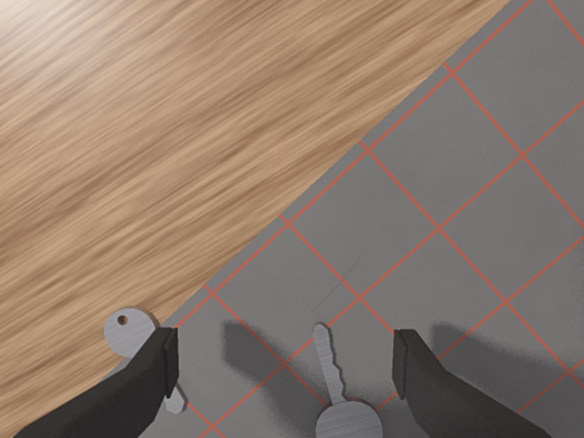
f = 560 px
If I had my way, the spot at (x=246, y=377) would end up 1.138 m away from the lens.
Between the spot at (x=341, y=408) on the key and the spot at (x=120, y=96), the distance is 0.142 m.
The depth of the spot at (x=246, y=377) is 0.215 m.
